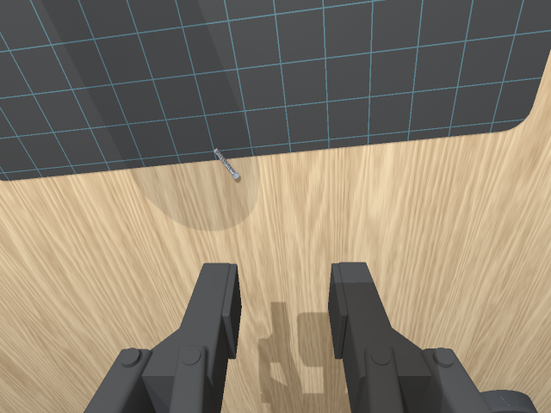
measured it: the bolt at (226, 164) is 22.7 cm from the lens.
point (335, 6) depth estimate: 17.6 cm
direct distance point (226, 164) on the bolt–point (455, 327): 26.1 cm
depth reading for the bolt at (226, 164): 22.7 cm
